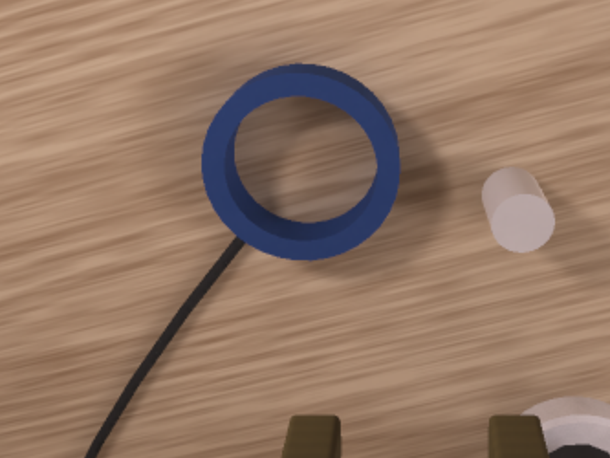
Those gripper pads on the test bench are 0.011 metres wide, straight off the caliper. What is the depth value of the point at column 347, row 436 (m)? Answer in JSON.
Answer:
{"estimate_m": 0.455}
